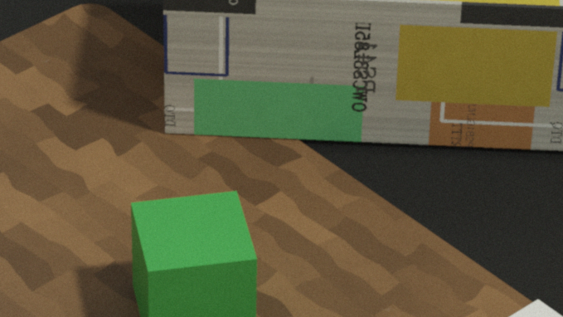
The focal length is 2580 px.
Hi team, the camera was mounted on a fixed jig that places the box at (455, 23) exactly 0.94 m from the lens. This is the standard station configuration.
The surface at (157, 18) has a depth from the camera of 1.041 m.
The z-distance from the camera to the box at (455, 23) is 0.94 m.
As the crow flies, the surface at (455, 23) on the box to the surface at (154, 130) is 0.125 m.
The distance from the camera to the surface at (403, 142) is 0.975 m.
